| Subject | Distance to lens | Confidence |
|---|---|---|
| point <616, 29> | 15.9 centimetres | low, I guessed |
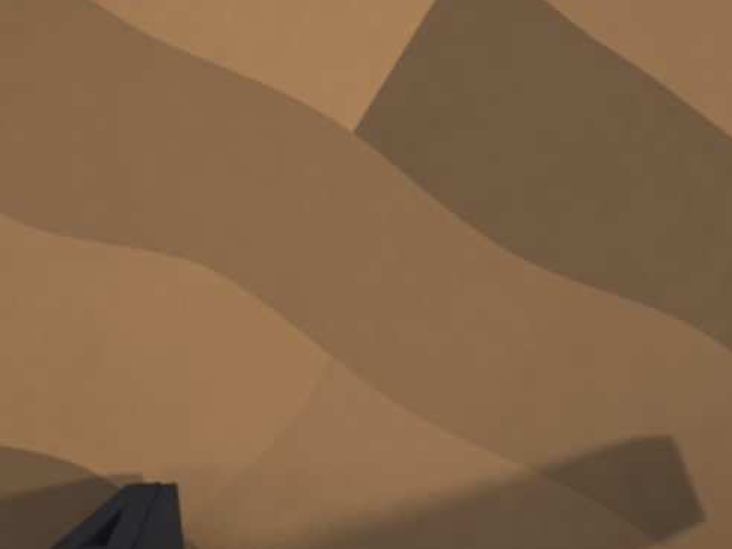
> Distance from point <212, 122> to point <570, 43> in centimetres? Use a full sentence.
The segment joining point <570, 43> and point <212, 122> has a length of 5.3 centimetres.
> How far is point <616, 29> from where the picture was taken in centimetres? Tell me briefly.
The depth at point <616, 29> is 15.7 centimetres.
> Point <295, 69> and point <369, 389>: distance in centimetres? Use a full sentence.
The direct distance between point <295, 69> and point <369, 389> works out to 4.6 centimetres.
